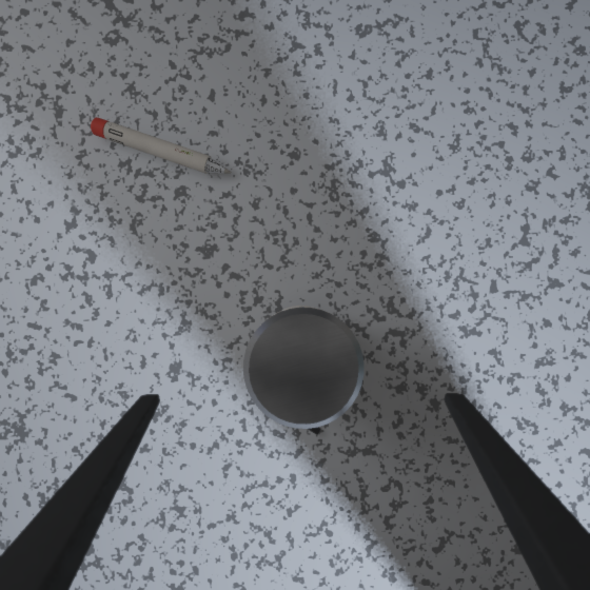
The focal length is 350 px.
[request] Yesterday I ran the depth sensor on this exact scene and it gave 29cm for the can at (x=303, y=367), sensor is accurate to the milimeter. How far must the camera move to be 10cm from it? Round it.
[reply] It works out to 19cm.
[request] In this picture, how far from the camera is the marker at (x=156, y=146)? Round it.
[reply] Depth: 42cm.
